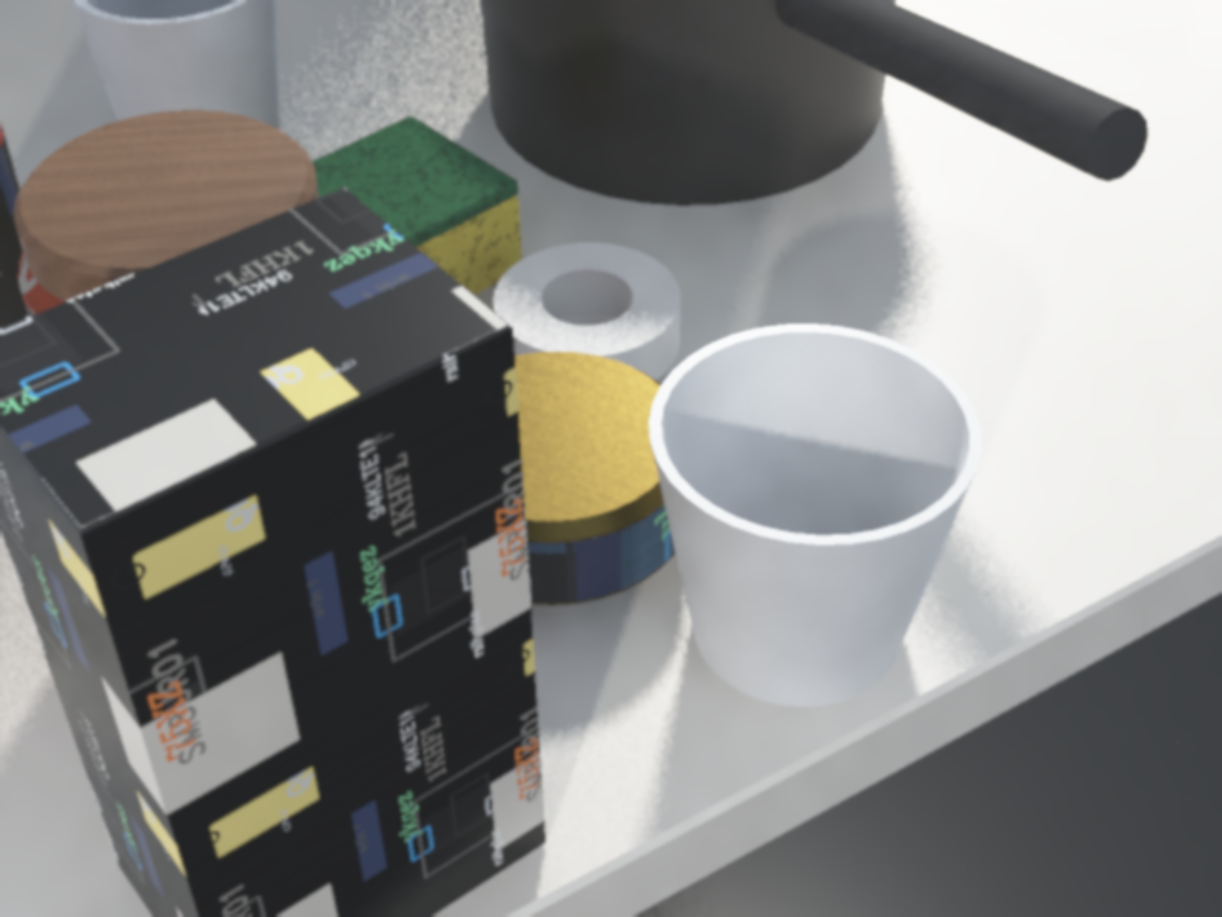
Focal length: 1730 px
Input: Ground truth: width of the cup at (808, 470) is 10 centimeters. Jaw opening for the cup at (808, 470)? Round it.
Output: 10 centimeters.
